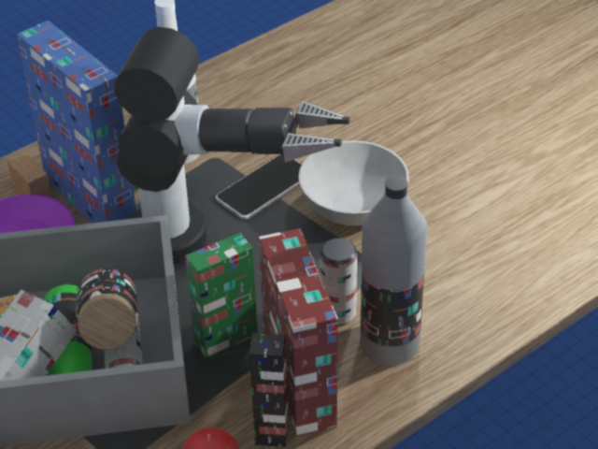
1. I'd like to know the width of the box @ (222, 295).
0.09 meters
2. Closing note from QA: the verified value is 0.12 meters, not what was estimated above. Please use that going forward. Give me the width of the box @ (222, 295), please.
0.12 meters
